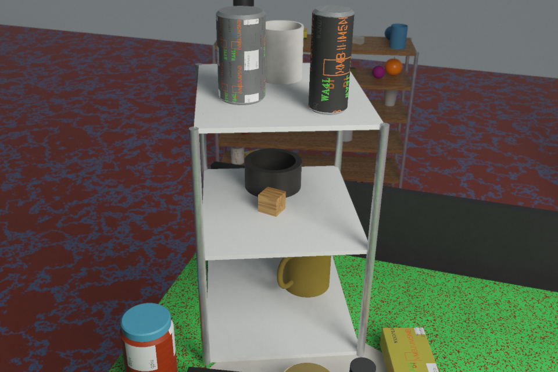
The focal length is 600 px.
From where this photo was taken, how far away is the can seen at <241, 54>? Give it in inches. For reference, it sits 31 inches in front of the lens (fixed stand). 31 inches.
